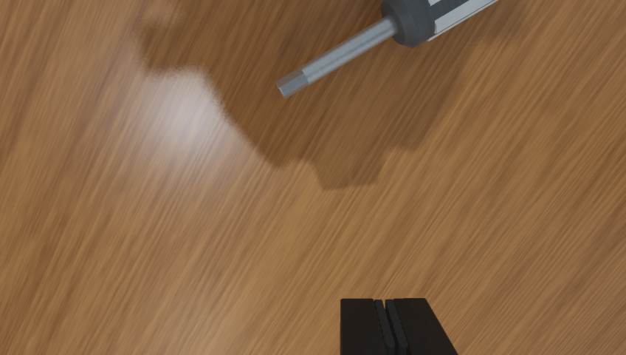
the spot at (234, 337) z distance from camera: 7.6 inches
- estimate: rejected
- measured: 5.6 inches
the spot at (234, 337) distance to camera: 5.6 inches
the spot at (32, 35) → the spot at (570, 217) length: 7.2 inches
